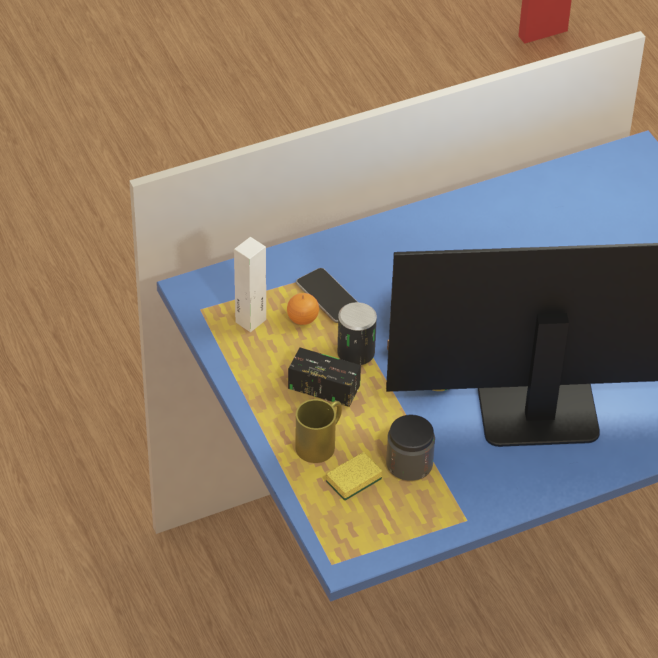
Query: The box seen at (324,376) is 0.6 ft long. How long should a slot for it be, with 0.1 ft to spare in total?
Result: 0.7 ft
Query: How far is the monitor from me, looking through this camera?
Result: 17.1 ft
